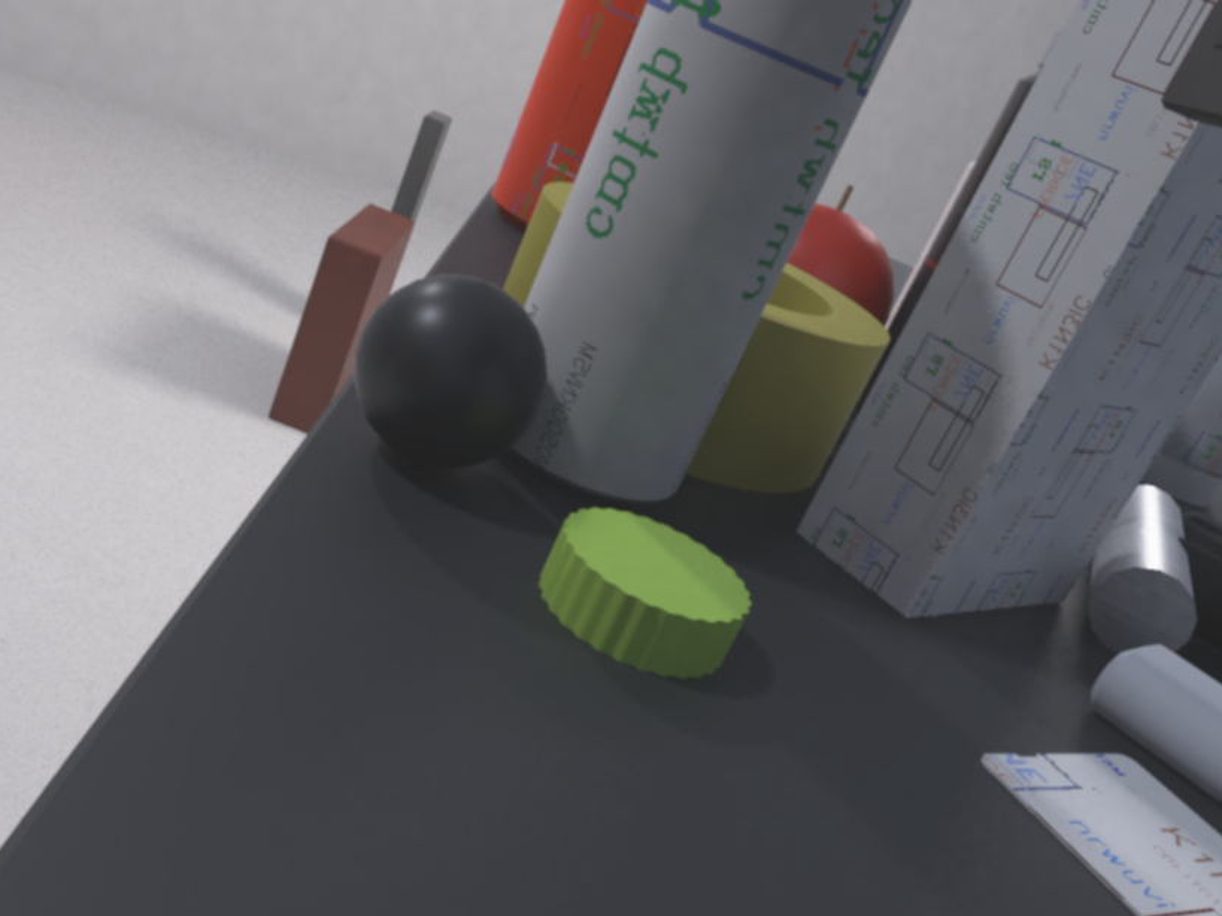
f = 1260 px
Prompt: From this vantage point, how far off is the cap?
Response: 236 mm

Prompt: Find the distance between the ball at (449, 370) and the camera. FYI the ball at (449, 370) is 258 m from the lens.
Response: 258 m can't be right. It looks like about 258 mm.

